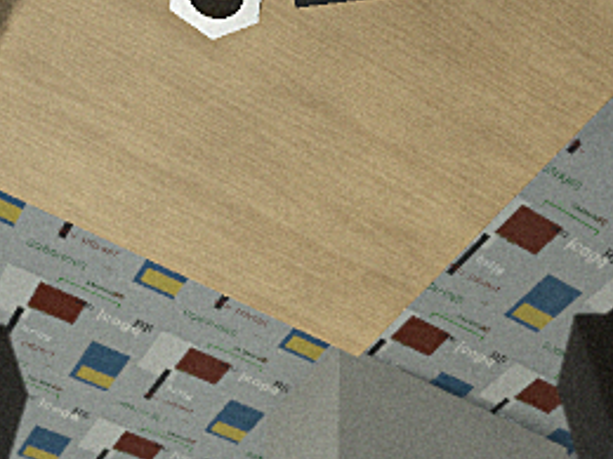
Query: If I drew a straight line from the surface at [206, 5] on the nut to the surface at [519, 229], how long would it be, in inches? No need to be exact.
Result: around 46 in
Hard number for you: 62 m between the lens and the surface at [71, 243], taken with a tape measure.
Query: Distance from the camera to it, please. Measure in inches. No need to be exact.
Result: Roughly 62 in. The 62 m figure must have the wrong number or unit.
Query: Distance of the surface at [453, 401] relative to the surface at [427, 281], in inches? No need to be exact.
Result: around 51 in
